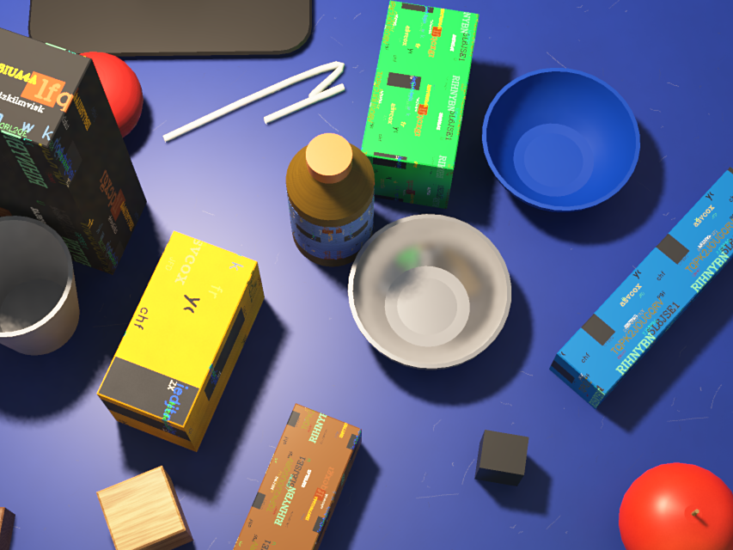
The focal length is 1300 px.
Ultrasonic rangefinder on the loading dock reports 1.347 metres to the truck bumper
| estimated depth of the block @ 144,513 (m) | 0.845 |
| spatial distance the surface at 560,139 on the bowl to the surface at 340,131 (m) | 0.166 |
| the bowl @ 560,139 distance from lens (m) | 0.984 |
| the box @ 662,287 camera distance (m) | 0.906 |
